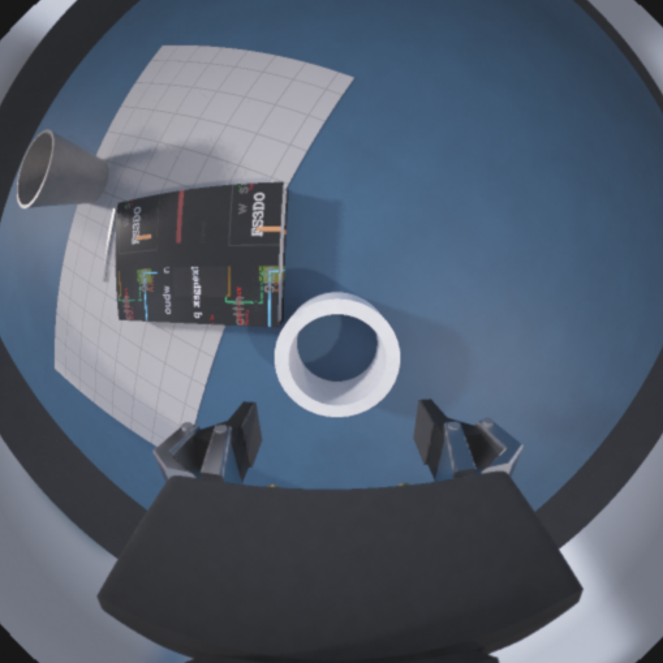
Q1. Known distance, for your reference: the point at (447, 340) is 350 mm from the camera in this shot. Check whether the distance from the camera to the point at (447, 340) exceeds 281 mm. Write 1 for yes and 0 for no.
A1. 1

